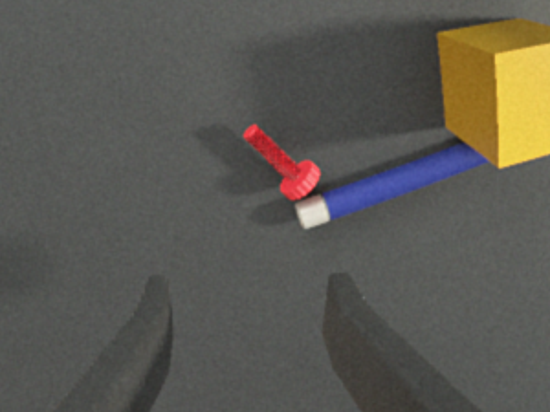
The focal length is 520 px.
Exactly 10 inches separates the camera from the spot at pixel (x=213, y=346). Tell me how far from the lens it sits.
The camera is separated from the spot at pixel (x=213, y=346) by 10 inches.
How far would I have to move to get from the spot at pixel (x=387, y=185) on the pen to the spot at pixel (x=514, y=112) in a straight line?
Straight-line distance, the spot at pixel (x=387, y=185) on the pen to the spot at pixel (x=514, y=112): 2.5 inches.
